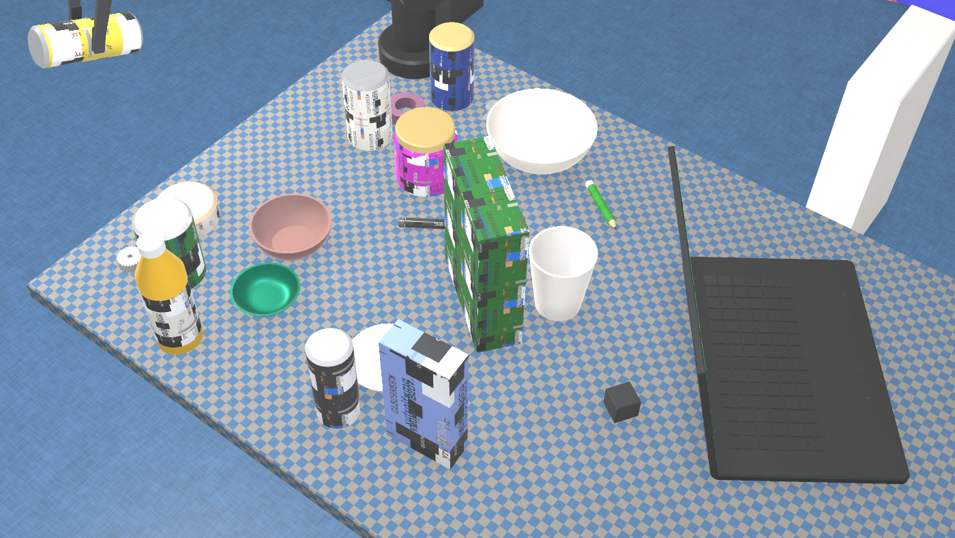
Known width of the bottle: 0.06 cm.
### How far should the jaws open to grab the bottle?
I think there's been a mix-up: it looks like 0.06 m, not 0.06 cm.

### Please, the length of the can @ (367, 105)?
0.13 m

